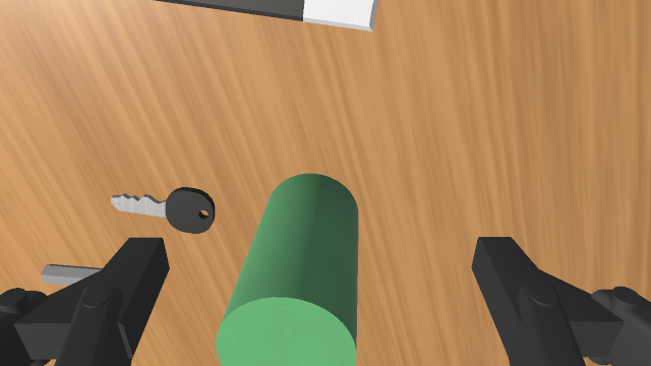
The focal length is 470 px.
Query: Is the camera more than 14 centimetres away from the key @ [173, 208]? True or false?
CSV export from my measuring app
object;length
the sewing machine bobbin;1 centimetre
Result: true
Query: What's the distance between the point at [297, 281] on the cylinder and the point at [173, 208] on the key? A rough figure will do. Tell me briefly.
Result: Looks like 9 centimetres.
